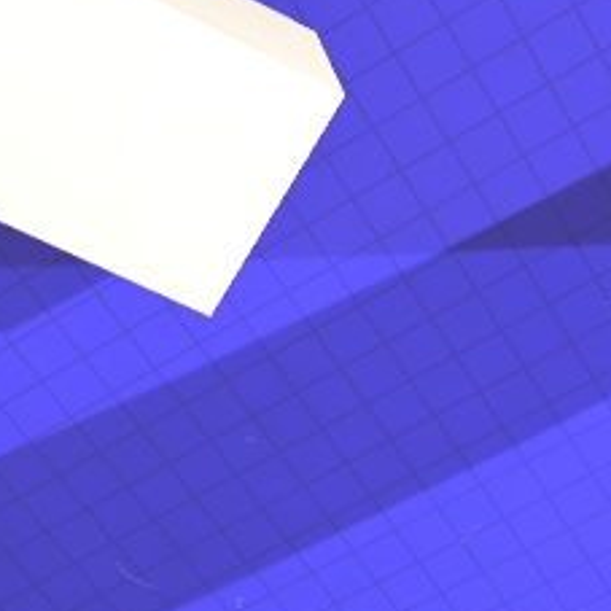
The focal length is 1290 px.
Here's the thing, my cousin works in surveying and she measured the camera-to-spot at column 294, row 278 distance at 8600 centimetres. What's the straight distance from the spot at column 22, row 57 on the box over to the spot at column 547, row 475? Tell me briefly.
Looks like 26 centimetres.
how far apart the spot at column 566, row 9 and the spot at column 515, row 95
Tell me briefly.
Close to 3 centimetres.
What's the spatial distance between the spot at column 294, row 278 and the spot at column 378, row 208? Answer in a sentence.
It comes to 4 centimetres.
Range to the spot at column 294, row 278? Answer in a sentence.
It looks closer to 43 centimetres, so I'd double-check that 8600 centimetres.
